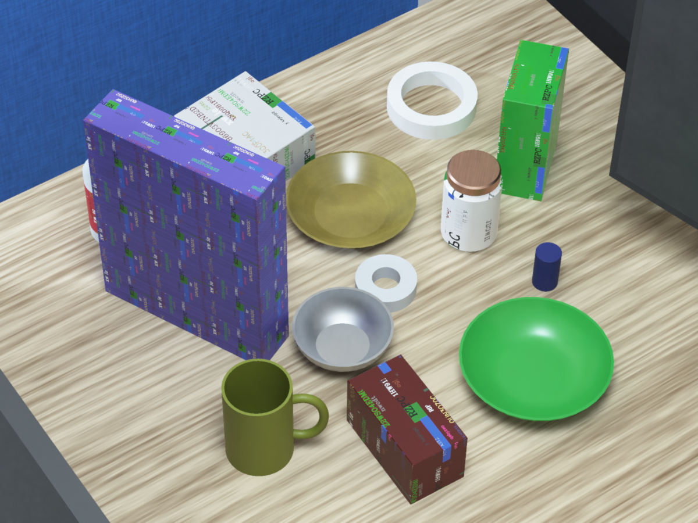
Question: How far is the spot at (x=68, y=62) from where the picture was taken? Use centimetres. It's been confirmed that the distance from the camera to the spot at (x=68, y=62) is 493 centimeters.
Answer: 493

